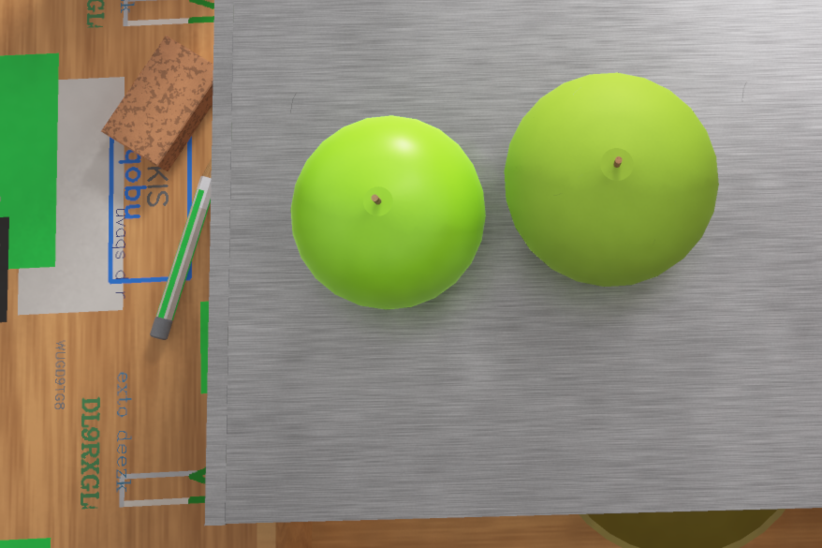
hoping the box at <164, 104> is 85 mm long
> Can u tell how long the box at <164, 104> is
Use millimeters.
70
